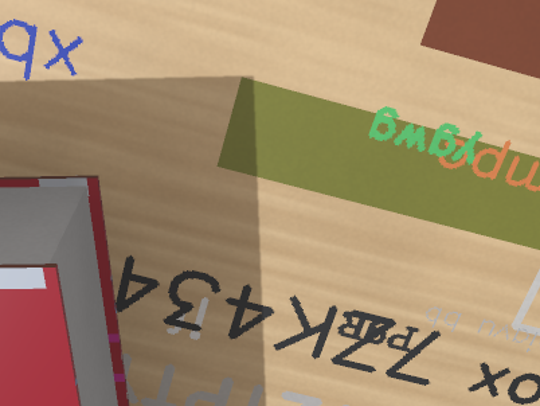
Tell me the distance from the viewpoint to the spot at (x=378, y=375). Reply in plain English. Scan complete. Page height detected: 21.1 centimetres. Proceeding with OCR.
The spot at (x=378, y=375) is at a depth of 15.9 centimetres.

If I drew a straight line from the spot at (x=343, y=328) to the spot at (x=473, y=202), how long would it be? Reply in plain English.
Between the spot at (x=343, y=328) and the spot at (x=473, y=202), the distance is 3.4 centimetres.

